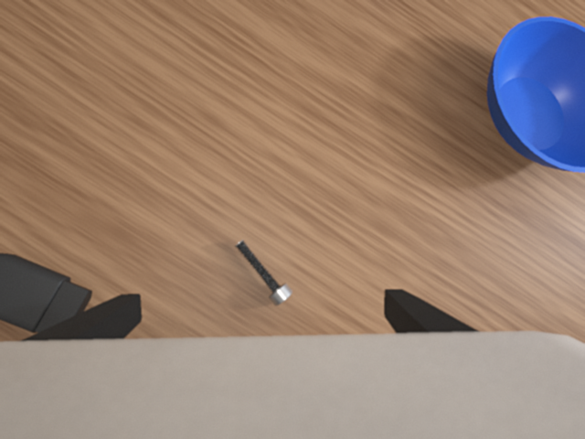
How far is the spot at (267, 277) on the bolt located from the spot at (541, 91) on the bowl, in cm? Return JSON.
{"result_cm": 22.1}
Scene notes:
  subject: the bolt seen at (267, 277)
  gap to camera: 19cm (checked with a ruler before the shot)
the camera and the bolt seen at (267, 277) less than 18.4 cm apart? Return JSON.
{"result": false}
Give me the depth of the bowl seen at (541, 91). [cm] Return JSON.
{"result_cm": 25.4}
